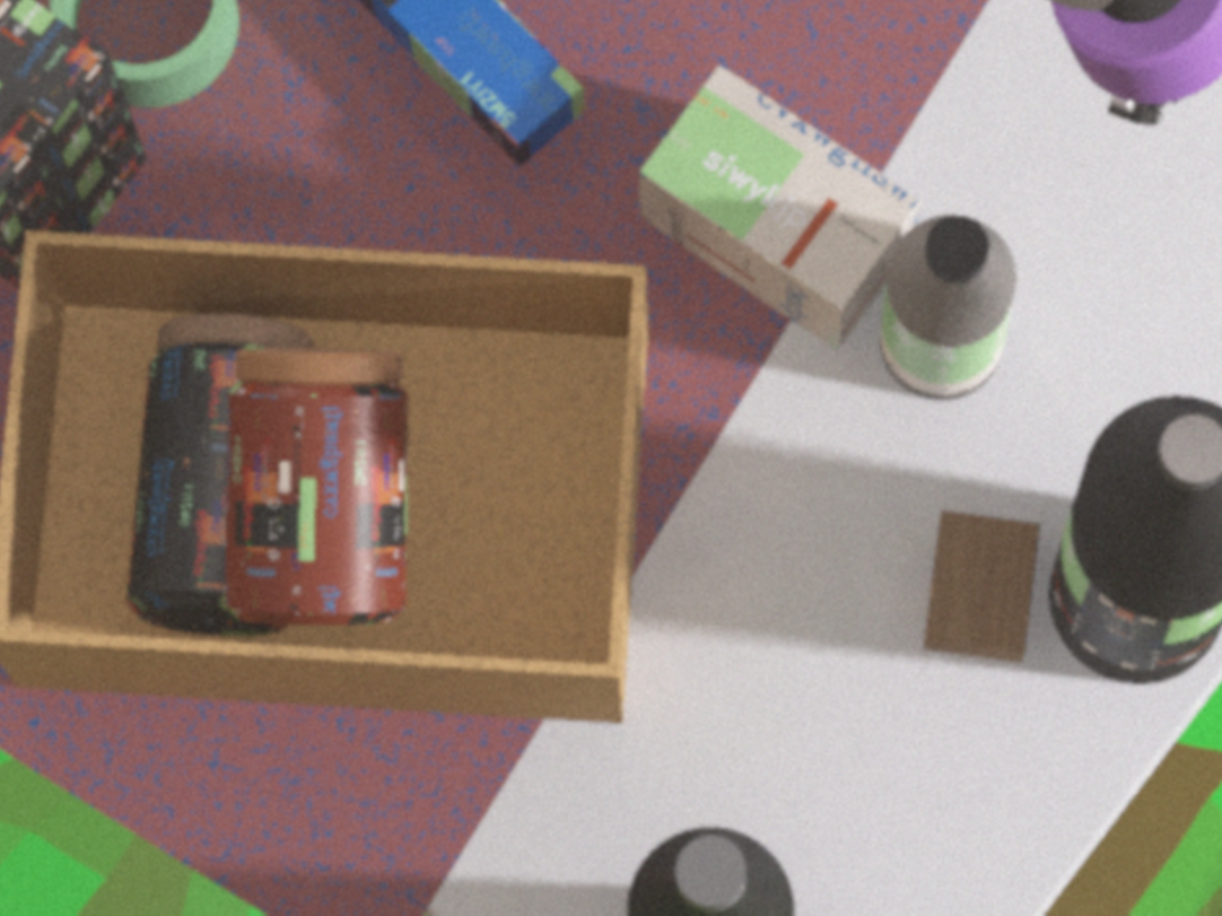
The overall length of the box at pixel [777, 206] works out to 0.4 feet.
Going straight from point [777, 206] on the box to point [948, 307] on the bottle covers 0.4 feet.
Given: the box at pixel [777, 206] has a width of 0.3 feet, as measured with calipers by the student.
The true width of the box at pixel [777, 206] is 0.3 feet.
